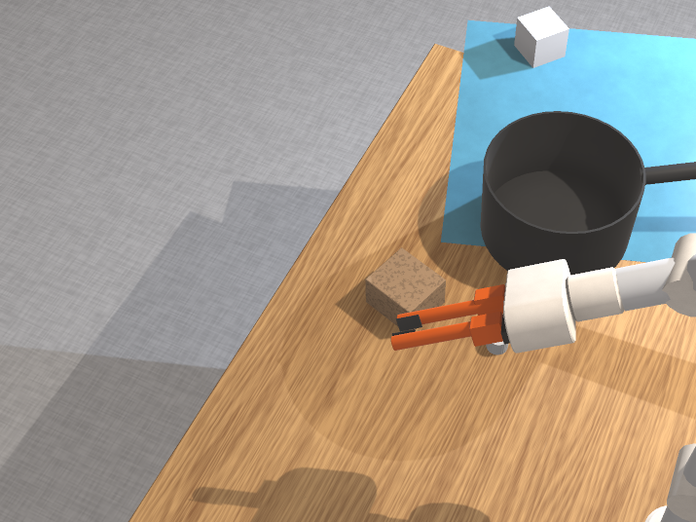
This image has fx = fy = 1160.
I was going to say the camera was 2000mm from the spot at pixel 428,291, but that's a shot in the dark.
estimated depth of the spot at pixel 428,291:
1398mm
